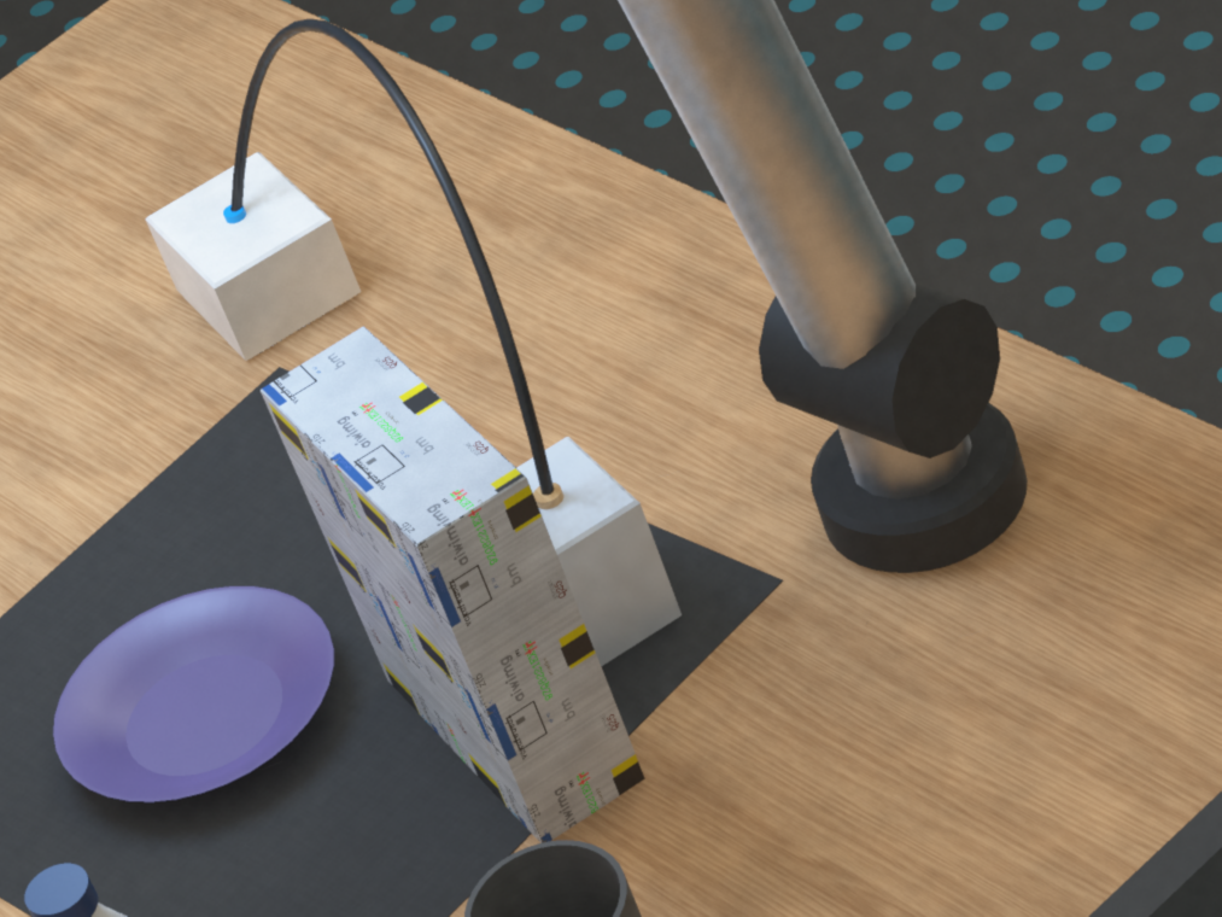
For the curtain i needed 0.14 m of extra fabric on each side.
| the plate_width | 0.16 m. |
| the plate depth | 2.19 m. |
